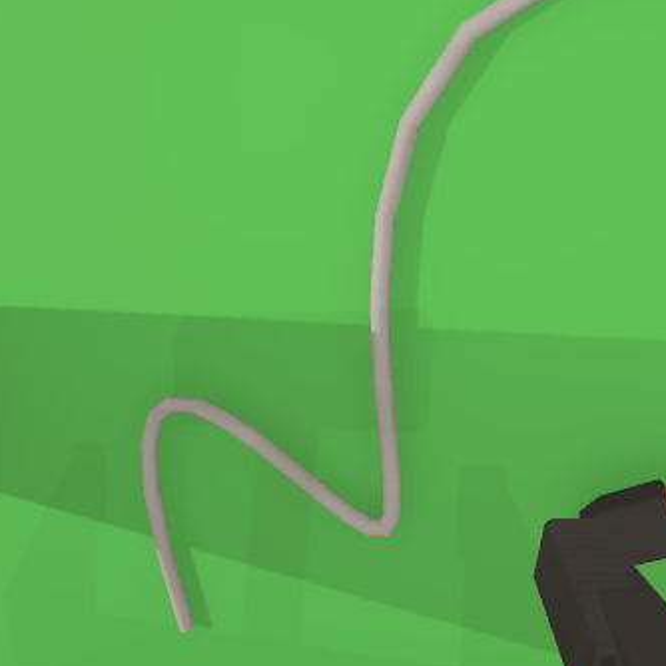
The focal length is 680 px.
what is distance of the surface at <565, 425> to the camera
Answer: It's 17.3 cm away.
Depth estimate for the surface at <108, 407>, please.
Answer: That's 22.4 cm.
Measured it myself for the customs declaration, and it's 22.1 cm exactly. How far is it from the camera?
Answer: I'll go with the given 22.1 cm.
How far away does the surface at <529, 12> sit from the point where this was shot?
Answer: That's 14 cm.
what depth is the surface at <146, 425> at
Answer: Depth: 21.2 cm.
